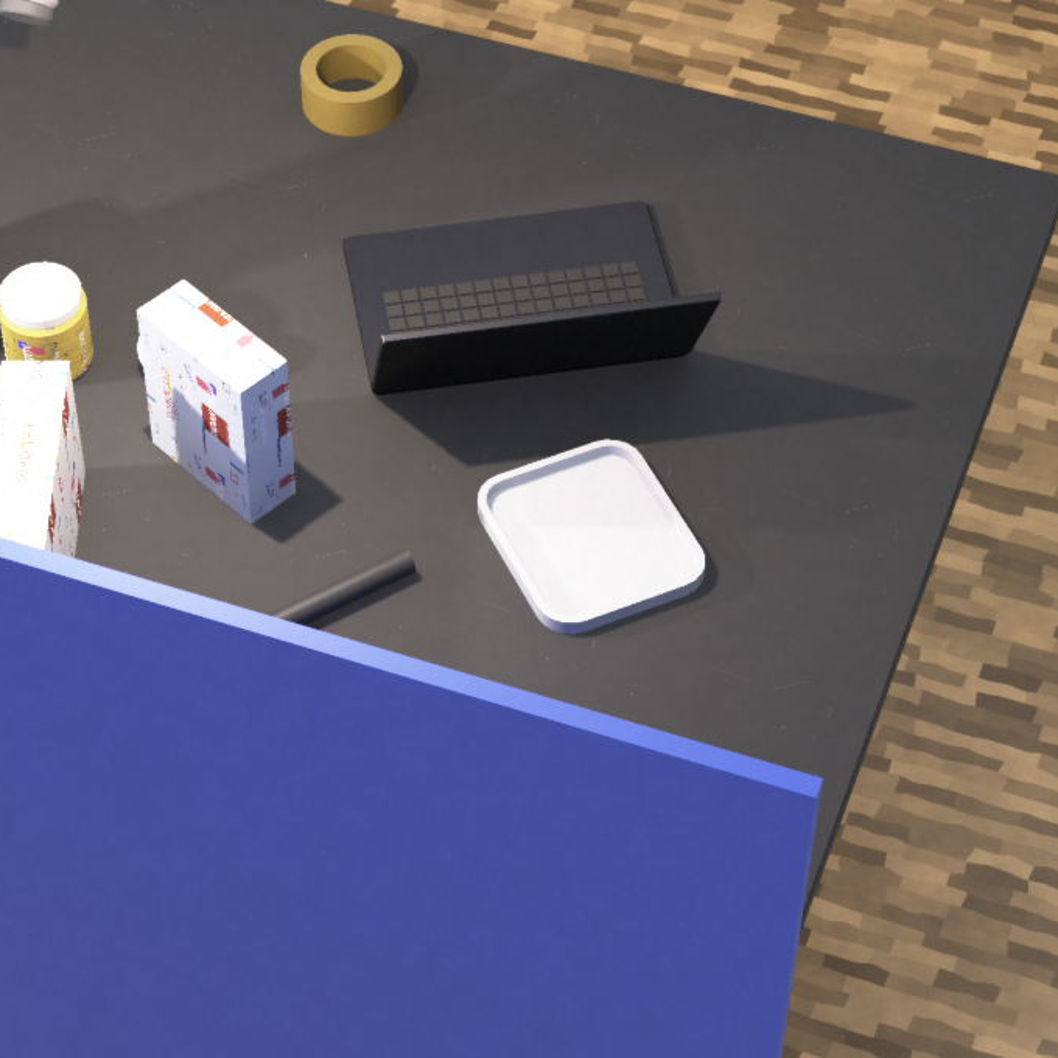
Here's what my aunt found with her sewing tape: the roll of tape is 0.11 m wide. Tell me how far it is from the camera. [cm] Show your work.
Real size = 11.0 cm (from the question)
Endpoints: (302, 85), (402, 85)
Size in pixels = 402 - 302 = 100 px
Focal length ~ 3130 px
Distance = focal length * real size / size in pixels = 3130 * 11.0 / 100 = 344.3 cm
